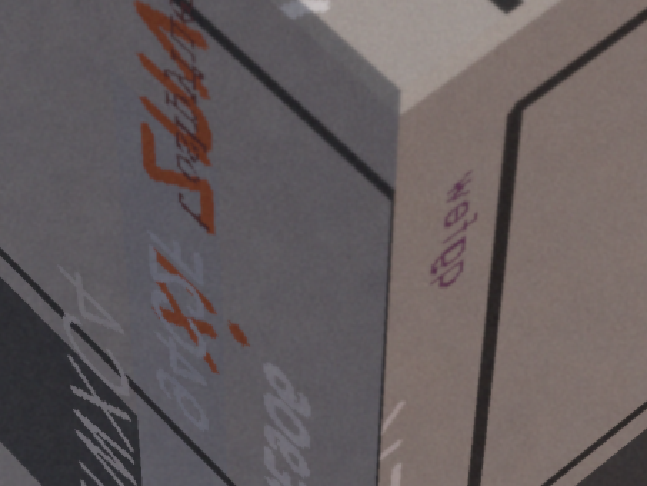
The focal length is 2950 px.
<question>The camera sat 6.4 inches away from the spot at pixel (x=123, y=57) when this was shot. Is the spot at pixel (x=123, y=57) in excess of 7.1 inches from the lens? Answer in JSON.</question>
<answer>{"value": false}</answer>
